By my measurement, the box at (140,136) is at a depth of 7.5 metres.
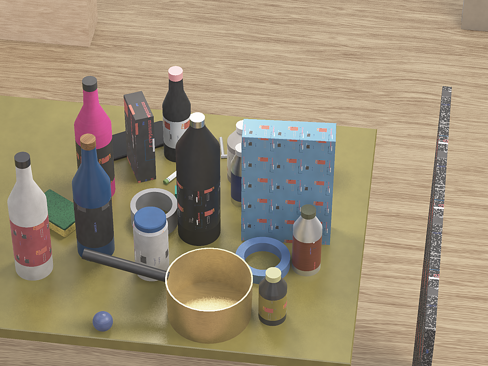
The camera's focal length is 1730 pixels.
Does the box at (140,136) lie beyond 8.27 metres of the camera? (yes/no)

No

